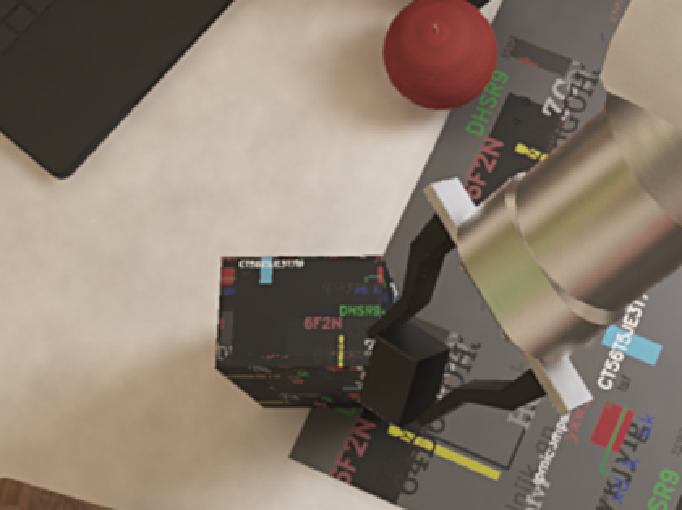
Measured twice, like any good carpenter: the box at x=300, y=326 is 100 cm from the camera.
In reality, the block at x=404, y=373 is 4.1 cm wide.
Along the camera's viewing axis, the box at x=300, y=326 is 100 cm out.
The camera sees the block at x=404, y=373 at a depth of 78.1 cm.
